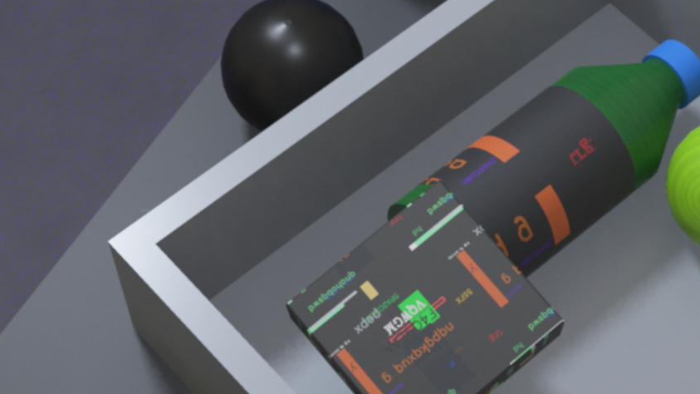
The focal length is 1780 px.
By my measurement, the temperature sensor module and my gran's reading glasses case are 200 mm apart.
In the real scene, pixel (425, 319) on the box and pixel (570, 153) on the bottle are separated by 112 mm, point to point.
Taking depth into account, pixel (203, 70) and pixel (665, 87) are 1211 mm apart.
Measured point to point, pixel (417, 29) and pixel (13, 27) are 1290 mm apart.
